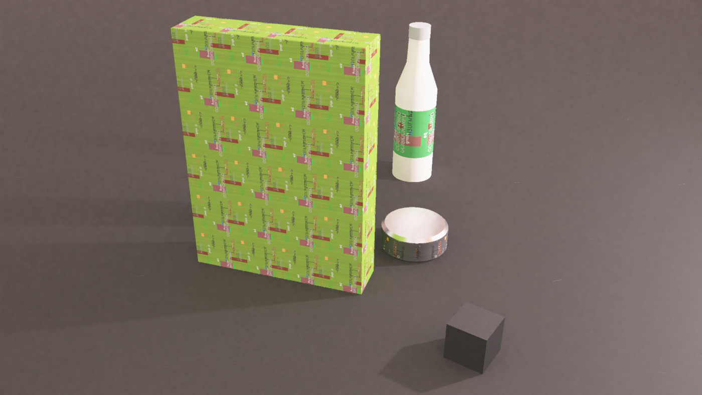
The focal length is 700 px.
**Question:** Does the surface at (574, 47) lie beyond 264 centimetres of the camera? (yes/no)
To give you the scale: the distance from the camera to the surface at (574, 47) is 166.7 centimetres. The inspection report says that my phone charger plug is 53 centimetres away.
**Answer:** no

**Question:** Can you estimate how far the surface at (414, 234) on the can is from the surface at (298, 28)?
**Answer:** 29.2 centimetres

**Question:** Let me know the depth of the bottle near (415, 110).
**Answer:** 100.9 centimetres

